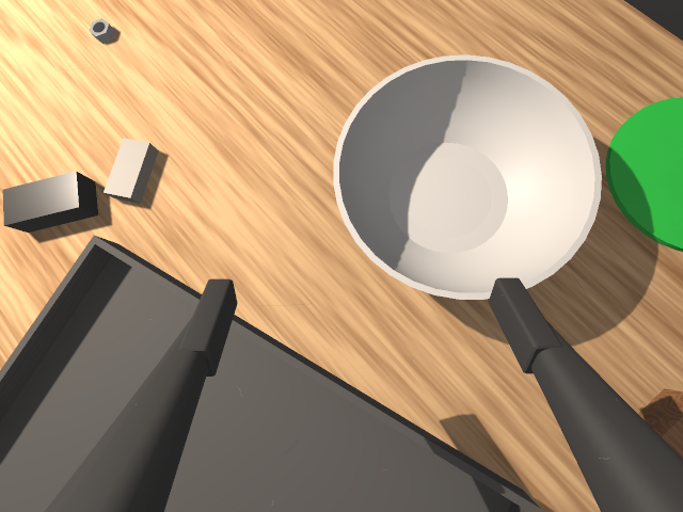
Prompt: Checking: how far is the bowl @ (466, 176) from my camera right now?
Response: roughly 21.6 cm

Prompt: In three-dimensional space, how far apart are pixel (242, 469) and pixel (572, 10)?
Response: roughly 33.9 cm

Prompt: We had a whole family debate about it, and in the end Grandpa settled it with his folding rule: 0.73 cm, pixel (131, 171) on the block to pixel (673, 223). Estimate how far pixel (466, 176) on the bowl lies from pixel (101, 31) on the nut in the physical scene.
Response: roughly 26.4 cm

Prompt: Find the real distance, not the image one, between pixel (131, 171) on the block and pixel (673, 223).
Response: About 31.2 cm, going by the photo. Is 0.73 cm a typo?

